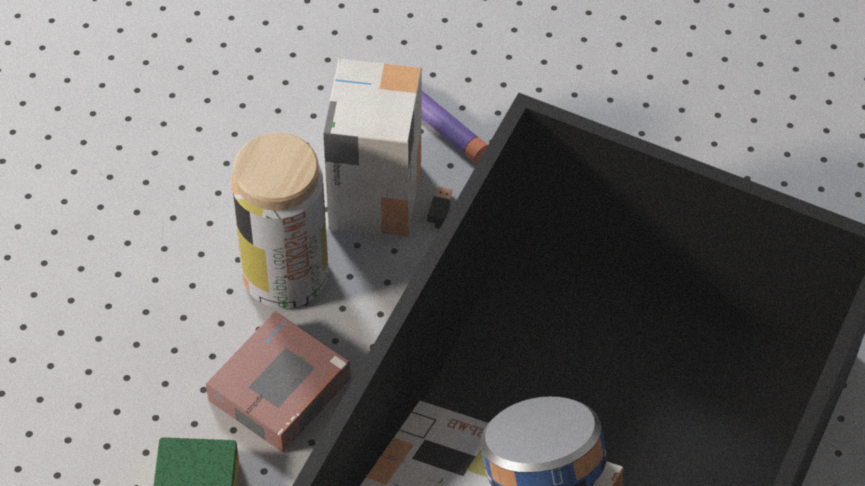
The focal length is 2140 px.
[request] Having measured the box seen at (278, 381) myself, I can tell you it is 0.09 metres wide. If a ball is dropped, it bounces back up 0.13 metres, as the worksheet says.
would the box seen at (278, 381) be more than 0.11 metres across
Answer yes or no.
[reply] No
